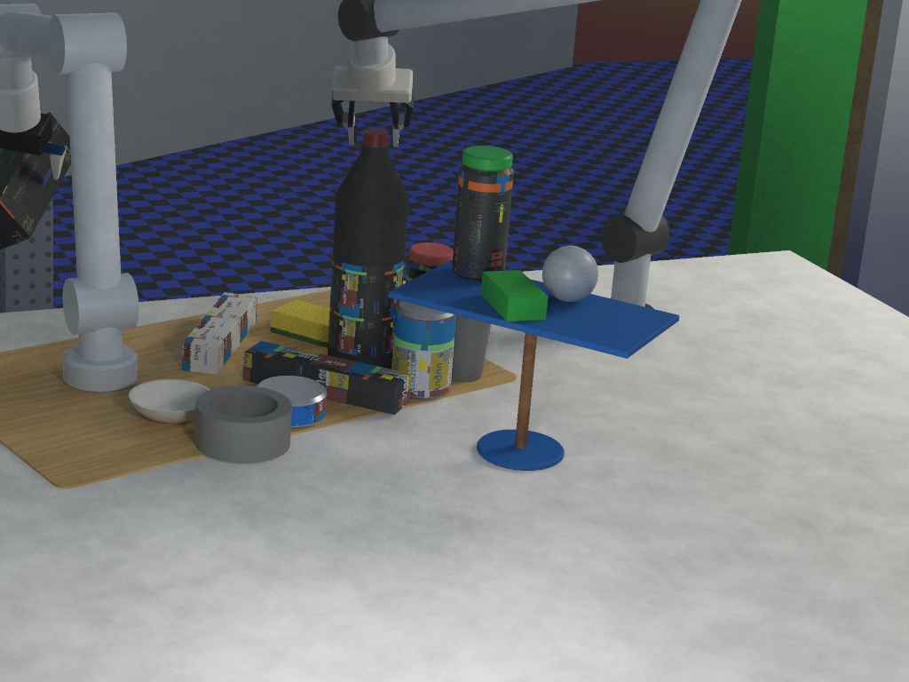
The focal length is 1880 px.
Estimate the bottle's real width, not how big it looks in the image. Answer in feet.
0.3

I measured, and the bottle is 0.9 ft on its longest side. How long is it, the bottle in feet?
0.9

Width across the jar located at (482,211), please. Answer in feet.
0.2

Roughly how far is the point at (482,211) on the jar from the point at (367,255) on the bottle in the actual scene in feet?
0.6

